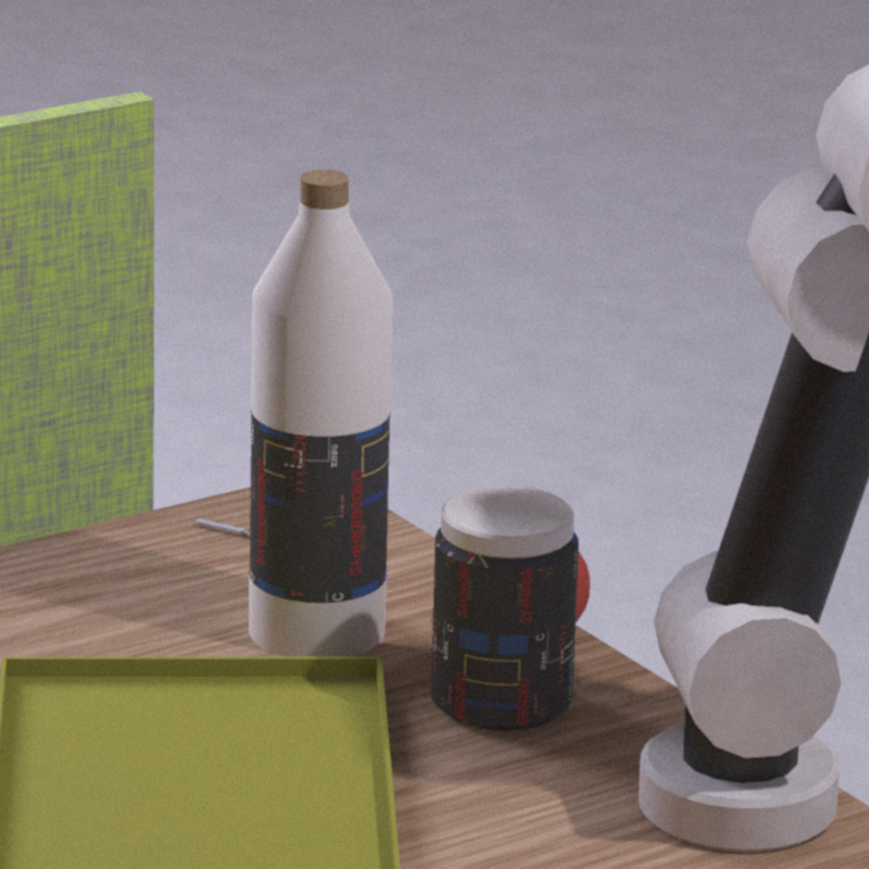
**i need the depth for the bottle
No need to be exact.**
287 centimetres

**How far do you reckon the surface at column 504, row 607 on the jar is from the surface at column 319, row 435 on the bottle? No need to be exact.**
17 centimetres

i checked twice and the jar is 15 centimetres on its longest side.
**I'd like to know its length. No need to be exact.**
15 centimetres

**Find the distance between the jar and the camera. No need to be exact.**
277 centimetres

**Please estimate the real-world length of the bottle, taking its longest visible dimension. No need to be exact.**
31 centimetres

